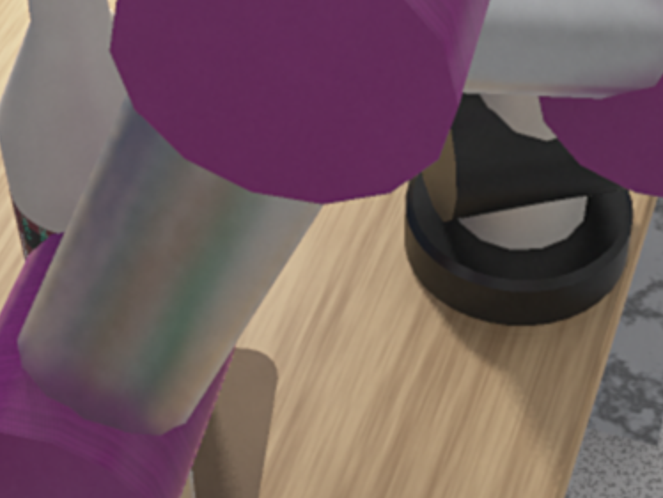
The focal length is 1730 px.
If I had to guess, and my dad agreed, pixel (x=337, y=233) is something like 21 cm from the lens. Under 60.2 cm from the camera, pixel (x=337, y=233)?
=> No.
